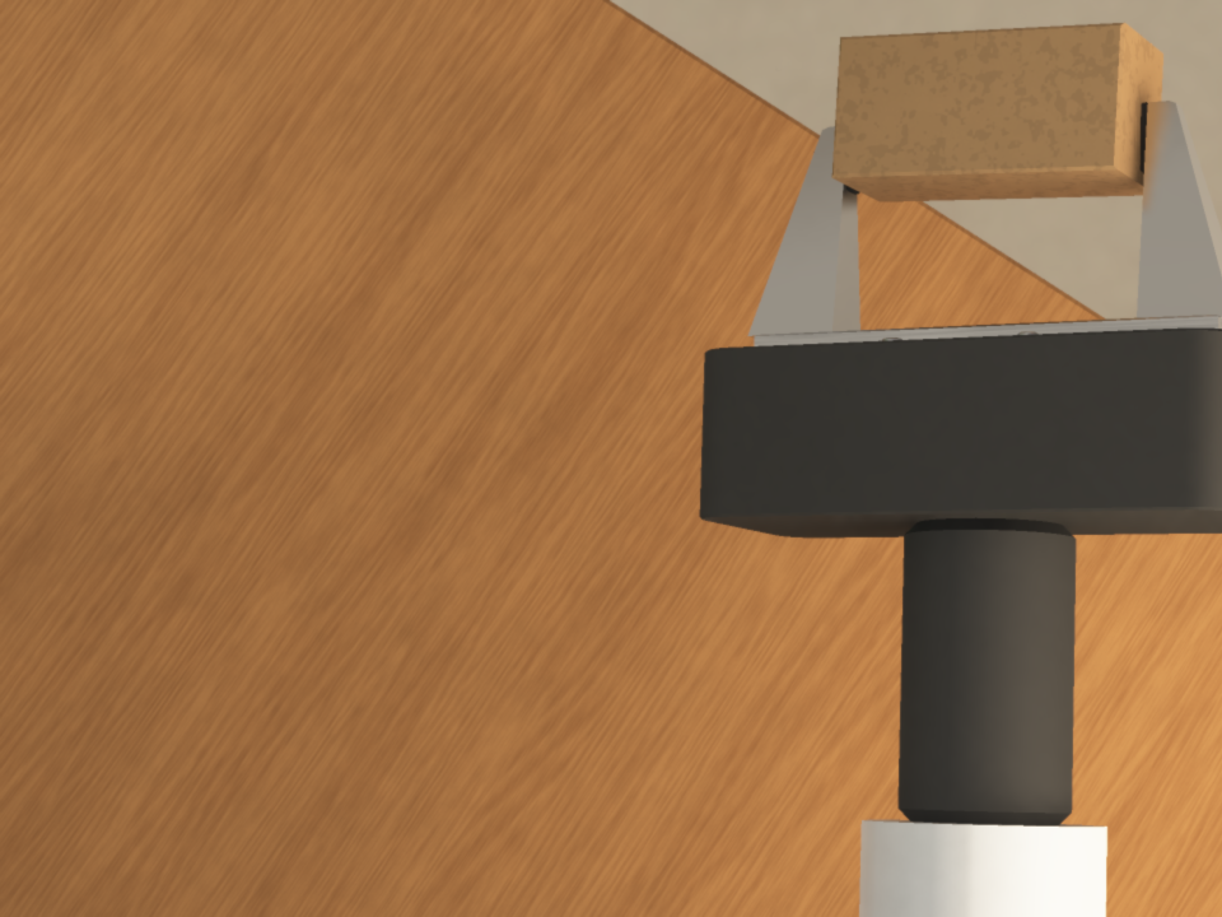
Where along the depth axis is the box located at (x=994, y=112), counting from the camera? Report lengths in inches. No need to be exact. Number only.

26

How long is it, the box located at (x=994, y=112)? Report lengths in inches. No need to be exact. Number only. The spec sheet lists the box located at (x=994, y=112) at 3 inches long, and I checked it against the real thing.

3

